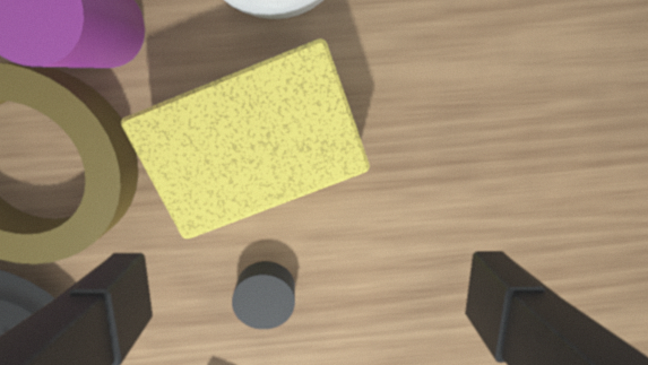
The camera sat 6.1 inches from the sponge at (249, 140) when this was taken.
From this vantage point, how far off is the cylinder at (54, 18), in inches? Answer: 4.8 inches
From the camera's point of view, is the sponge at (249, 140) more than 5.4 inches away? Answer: yes
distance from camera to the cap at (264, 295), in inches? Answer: 7.8 inches
